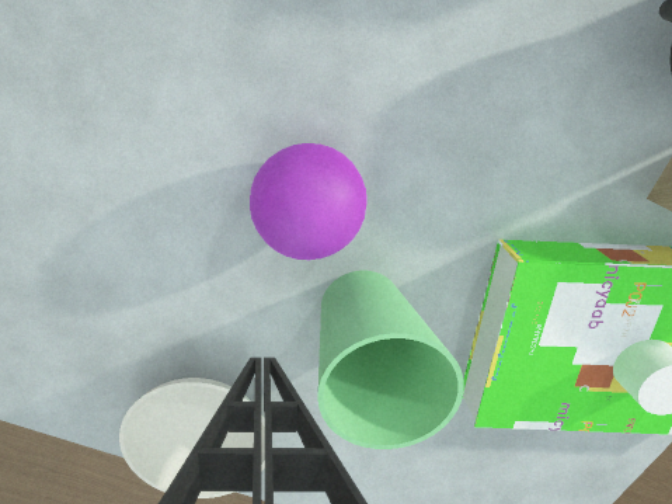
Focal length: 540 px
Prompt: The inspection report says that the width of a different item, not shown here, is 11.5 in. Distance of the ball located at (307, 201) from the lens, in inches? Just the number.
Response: 10.9

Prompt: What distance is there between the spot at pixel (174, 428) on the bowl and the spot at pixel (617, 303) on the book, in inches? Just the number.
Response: 12.5

